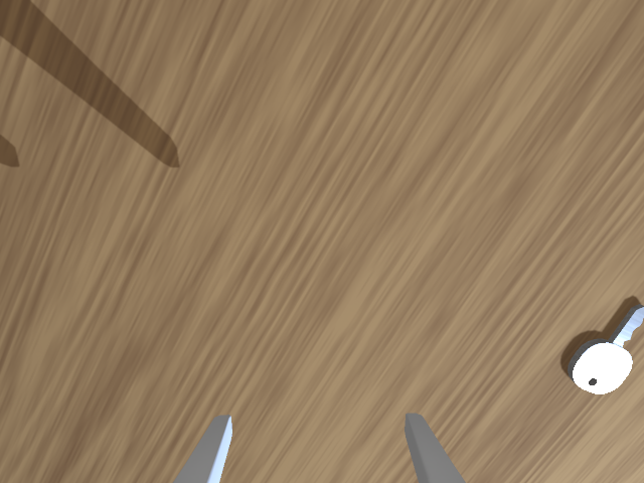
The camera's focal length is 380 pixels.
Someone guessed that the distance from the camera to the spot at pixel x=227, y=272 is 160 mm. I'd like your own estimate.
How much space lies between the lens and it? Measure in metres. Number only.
0.165
